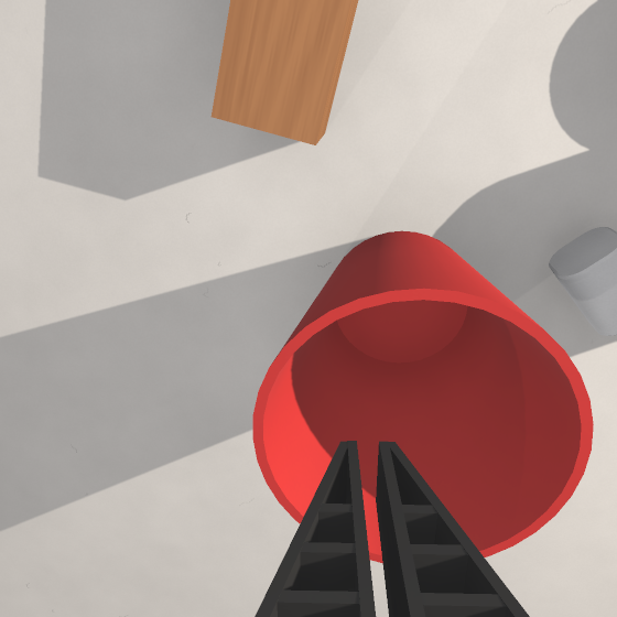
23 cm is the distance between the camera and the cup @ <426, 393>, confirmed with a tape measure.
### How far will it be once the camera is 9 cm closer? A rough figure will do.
14 cm.

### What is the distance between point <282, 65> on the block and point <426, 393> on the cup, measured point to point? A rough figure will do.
14 cm.

